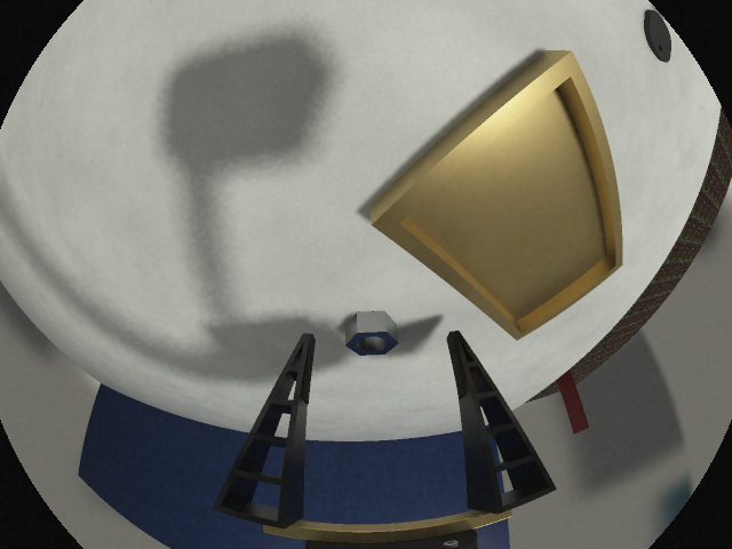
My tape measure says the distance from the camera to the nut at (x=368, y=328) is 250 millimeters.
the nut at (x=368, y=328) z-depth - 250 millimeters.
